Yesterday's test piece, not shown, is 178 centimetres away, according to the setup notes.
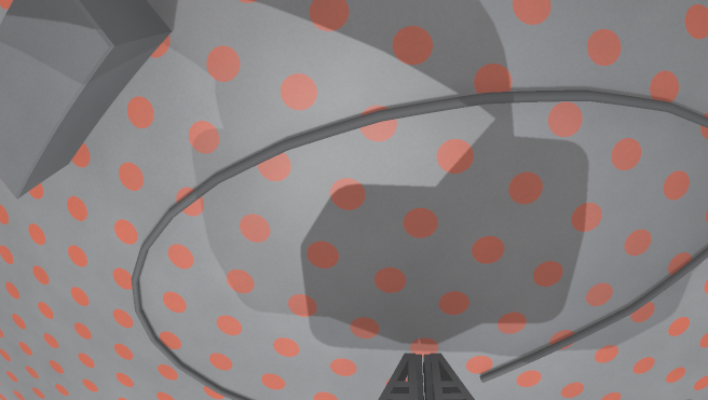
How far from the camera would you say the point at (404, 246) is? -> 13.6 centimetres
